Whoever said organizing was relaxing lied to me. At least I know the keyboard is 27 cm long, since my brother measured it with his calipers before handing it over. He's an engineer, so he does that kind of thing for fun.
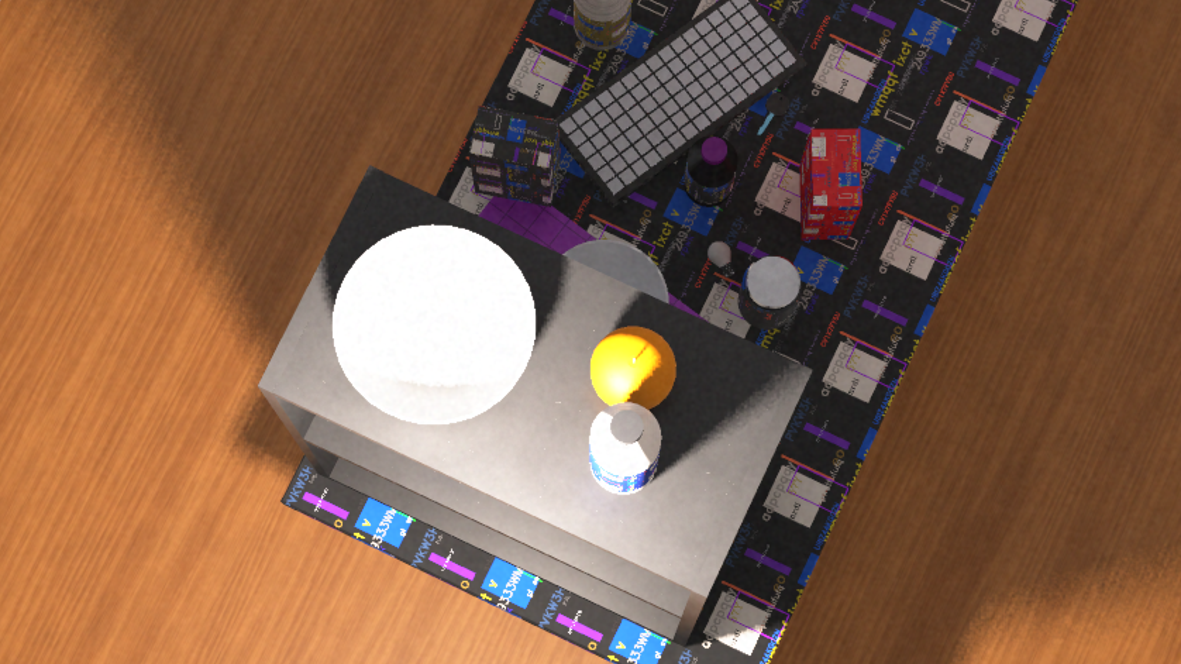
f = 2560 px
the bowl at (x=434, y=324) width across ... 18 cm.
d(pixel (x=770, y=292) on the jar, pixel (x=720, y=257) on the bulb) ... 11 cm.
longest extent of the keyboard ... 27 cm.
